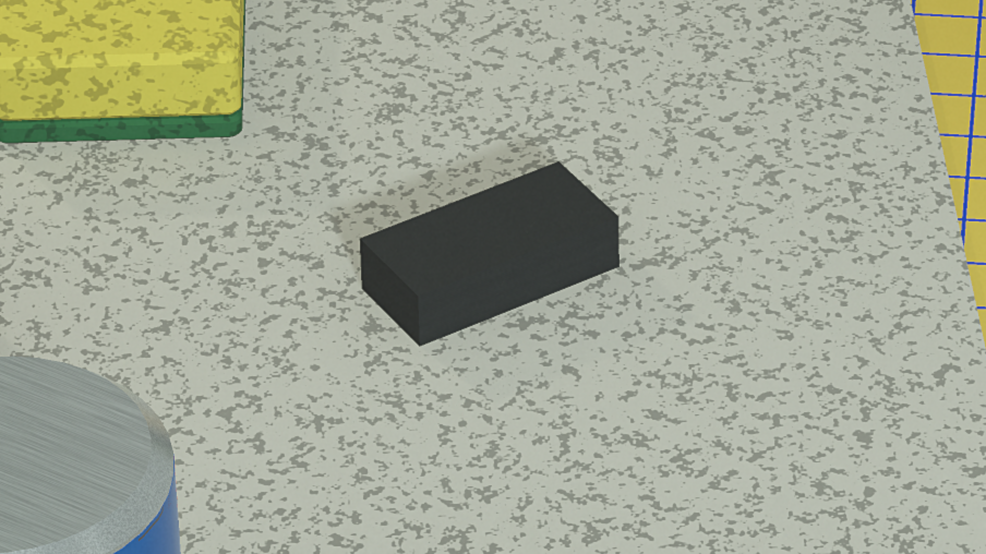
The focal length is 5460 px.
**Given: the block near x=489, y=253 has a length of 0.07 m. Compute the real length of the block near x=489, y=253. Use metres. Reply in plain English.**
0.07 m, as you mentioned.

